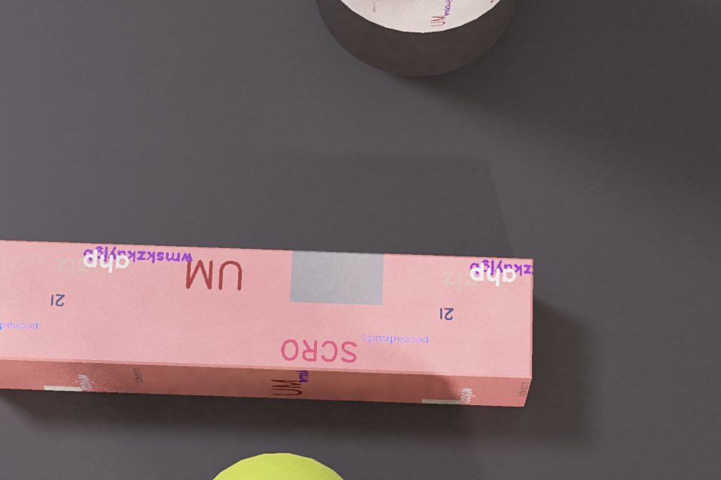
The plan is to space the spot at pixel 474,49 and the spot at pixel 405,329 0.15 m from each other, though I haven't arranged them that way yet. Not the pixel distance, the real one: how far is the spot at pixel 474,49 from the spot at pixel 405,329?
~0.121 m
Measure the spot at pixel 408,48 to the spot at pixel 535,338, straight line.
~0.113 m
